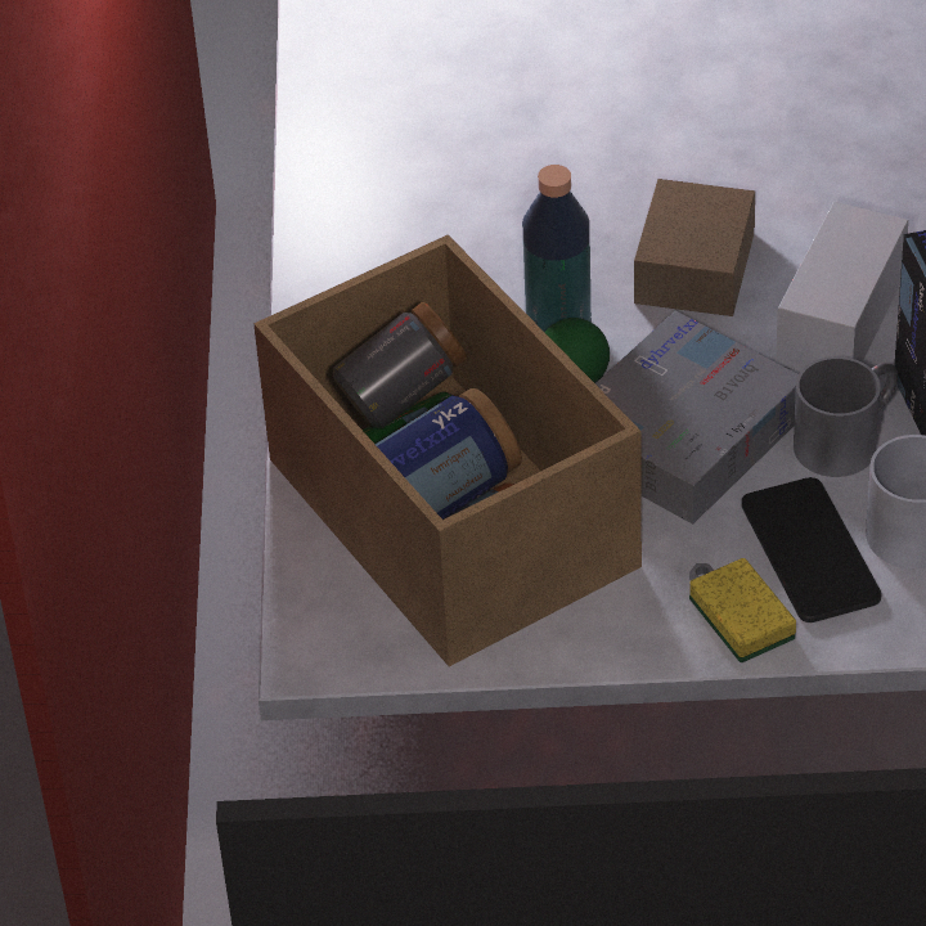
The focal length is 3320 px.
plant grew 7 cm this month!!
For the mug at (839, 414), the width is 7 cm.
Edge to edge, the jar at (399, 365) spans 7 cm.
